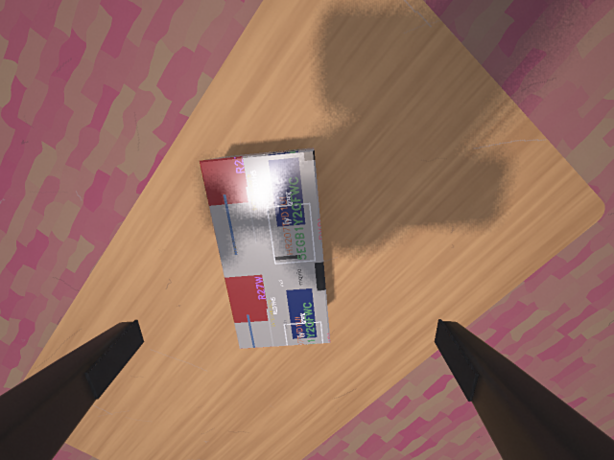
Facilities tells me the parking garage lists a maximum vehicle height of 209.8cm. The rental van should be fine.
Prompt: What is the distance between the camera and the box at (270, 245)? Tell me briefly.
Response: About 13.4cm.

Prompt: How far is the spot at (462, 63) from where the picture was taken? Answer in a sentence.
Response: The spot at (462, 63) sits about 13.9cm away.

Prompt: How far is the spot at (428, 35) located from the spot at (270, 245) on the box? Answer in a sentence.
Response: My estimate is 13.4cm.

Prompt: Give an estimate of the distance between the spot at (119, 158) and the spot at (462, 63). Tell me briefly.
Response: Around 19.9cm, point to point.

